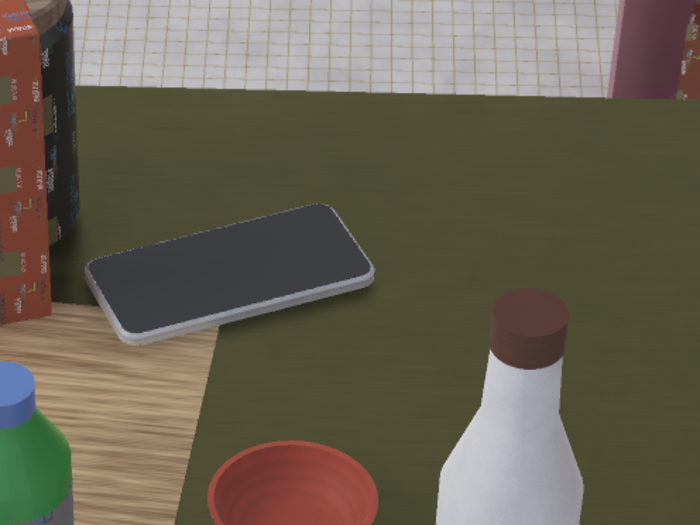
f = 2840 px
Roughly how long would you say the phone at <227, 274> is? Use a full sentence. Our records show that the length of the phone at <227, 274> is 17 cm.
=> The span of the phone at <227, 274> along its longest direction is 17 cm.
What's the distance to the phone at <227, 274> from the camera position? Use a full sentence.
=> The distance from the camera to the phone at <227, 274> is 176 cm.
